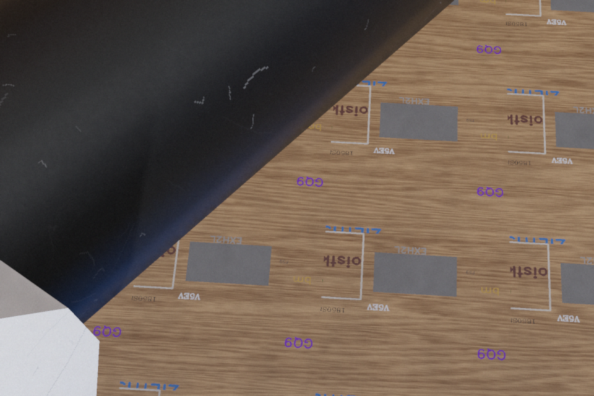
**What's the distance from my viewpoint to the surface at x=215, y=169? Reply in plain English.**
It's about 35.8 cm away.

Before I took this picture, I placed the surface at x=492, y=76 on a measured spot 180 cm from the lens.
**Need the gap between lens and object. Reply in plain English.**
Depth: 180 cm.

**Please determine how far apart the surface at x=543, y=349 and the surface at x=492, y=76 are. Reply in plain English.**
37.6 cm

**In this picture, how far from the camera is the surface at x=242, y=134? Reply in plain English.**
That's 36.8 cm.

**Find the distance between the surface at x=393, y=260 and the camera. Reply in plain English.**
165.9 cm.

